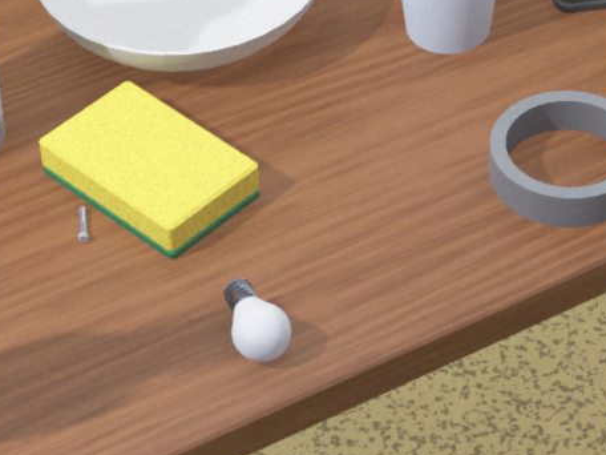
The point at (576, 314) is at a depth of 2.5 m.
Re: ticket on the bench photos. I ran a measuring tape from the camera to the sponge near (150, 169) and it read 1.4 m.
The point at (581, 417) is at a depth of 2.3 m.
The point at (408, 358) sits 1.3 m from the camera.
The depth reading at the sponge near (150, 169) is 1.4 m.
